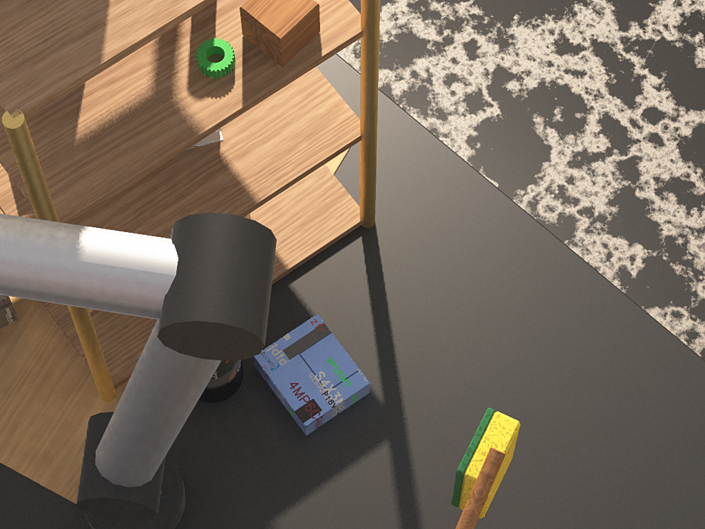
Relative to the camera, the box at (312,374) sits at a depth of 1.9 m.
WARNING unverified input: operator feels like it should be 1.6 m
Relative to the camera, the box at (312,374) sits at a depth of 1.9 m.
